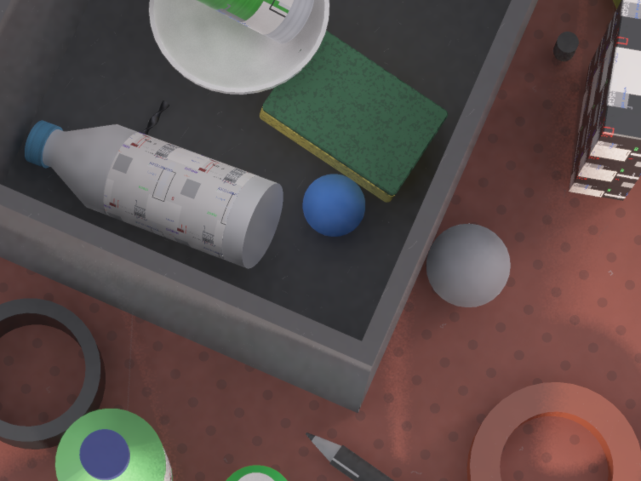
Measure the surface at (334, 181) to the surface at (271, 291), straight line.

about 0.3 feet

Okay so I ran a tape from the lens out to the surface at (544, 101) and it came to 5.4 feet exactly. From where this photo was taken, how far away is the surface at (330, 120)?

about 5.2 feet

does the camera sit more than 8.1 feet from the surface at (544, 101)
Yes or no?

no

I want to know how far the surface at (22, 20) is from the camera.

about 4.8 feet

